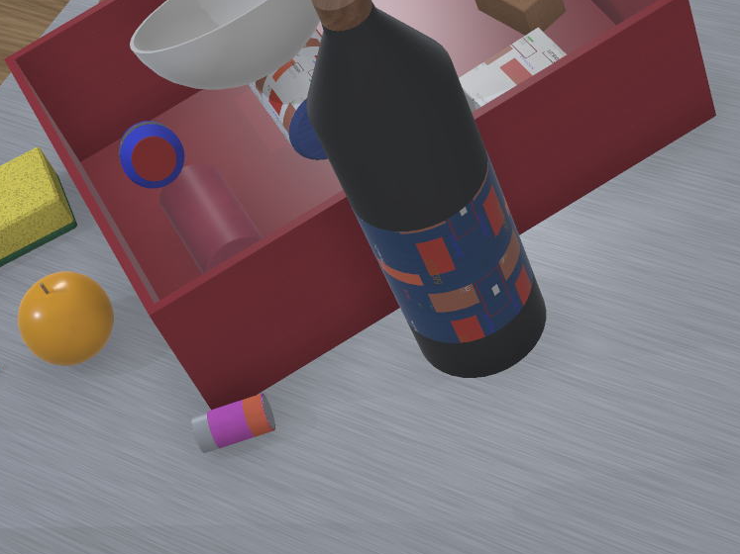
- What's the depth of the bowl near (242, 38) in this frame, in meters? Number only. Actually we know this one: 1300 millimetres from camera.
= 1.3
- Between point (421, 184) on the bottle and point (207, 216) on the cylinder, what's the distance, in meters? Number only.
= 0.282
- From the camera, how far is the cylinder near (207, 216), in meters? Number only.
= 1.351
